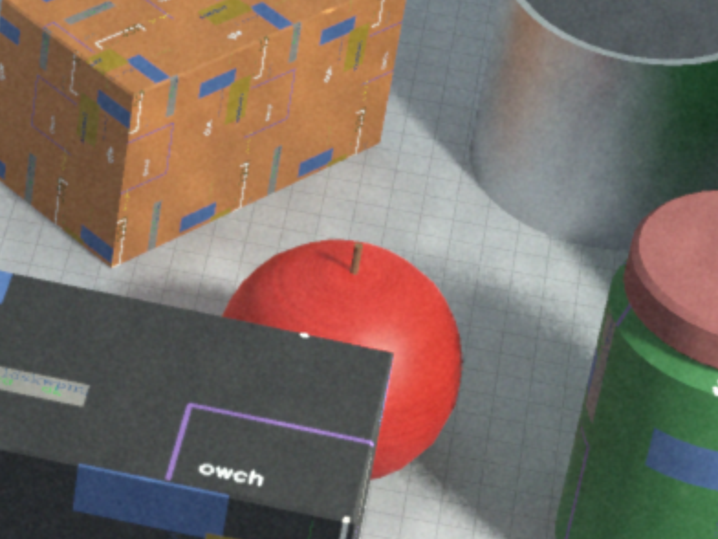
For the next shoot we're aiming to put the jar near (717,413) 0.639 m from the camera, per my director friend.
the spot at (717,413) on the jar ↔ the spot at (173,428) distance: 0.281 m
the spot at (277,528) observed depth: 0.845 m
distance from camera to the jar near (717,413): 1.098 m
